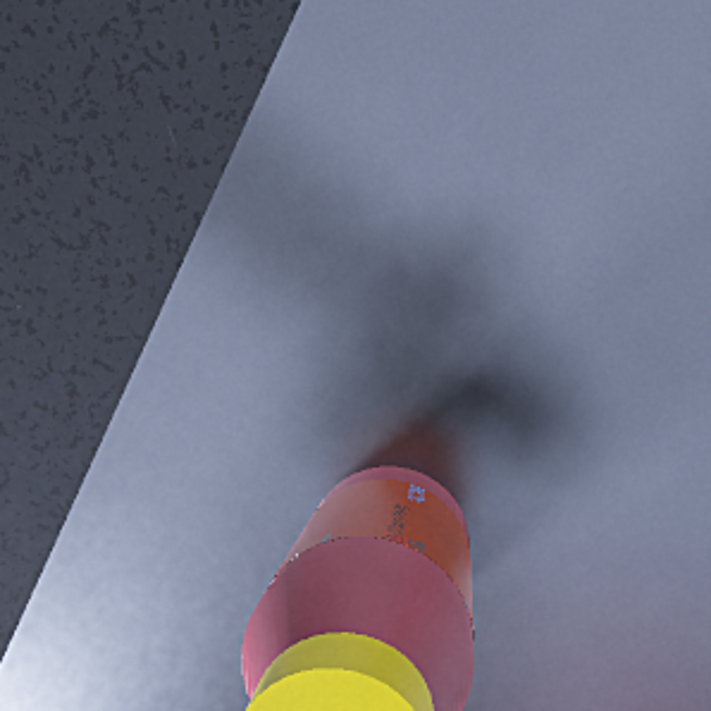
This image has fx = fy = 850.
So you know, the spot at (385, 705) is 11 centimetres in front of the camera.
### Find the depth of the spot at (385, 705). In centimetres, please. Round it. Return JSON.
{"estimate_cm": 11}

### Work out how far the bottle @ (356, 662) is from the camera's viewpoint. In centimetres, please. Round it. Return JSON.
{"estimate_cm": 11}

